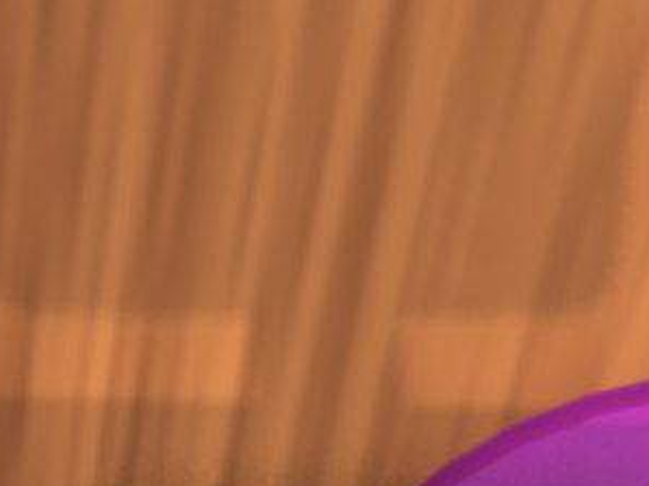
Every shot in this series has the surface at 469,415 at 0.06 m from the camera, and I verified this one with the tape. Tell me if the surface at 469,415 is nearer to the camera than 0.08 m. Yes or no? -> yes
